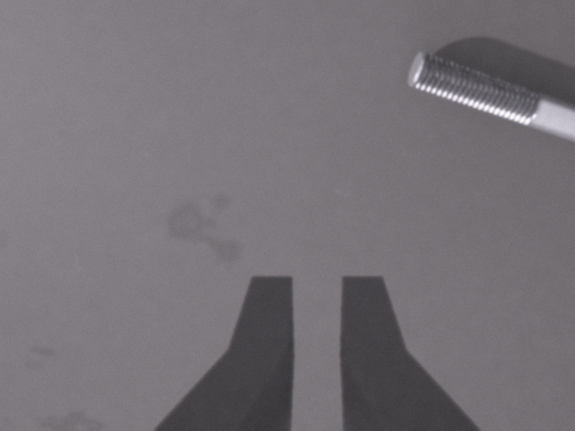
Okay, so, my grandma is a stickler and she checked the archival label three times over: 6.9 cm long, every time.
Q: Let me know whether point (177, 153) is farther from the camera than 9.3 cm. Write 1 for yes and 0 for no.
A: 1
